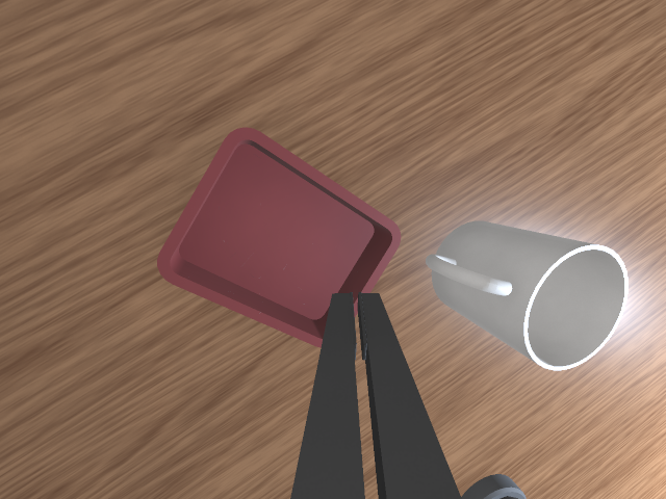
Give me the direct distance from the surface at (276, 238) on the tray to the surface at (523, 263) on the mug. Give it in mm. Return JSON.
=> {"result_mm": 169}
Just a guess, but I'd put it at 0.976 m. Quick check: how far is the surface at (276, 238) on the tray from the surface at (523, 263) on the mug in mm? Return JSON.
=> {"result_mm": 169}
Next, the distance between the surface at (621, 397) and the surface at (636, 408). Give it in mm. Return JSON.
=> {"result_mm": 42}
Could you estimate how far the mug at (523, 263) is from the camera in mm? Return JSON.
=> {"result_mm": 206}
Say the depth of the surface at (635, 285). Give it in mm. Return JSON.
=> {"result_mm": 372}
